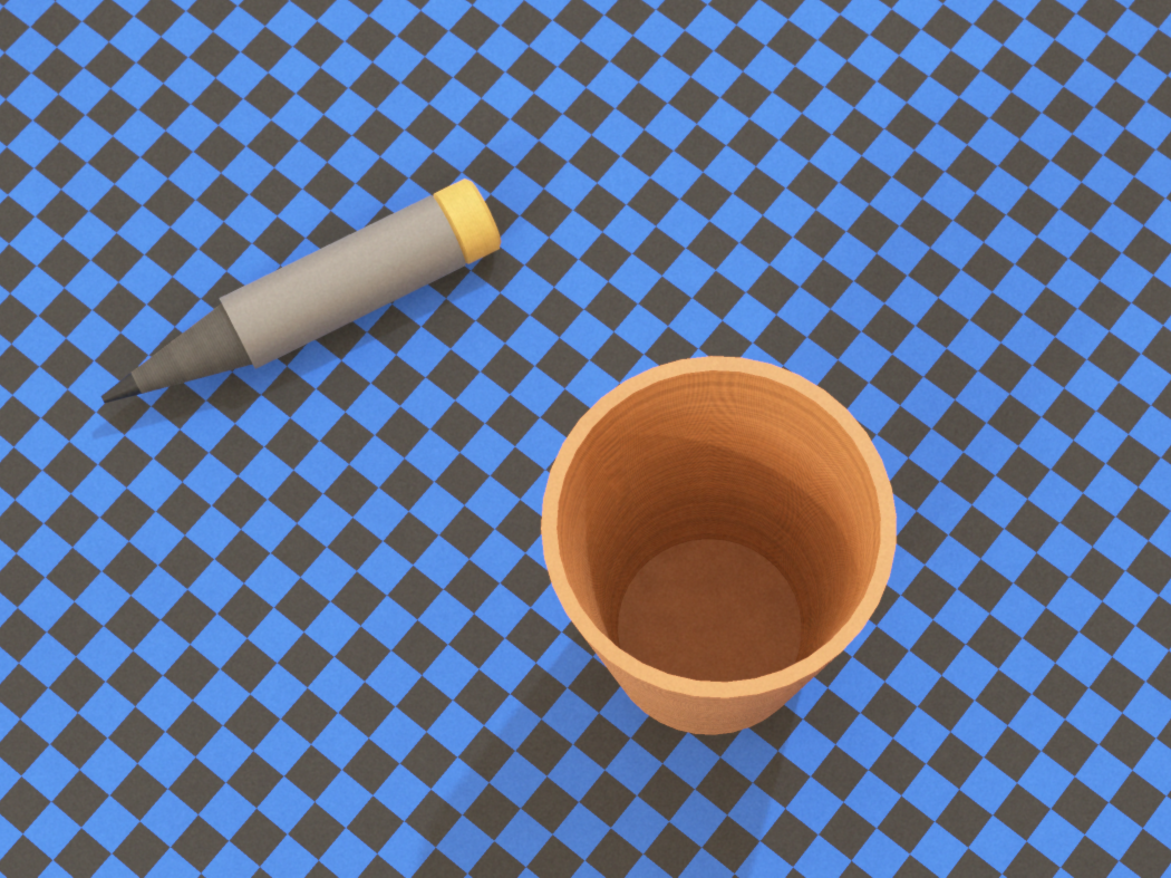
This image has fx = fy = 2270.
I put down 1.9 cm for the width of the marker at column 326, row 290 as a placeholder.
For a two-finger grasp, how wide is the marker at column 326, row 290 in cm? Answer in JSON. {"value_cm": 1.8}
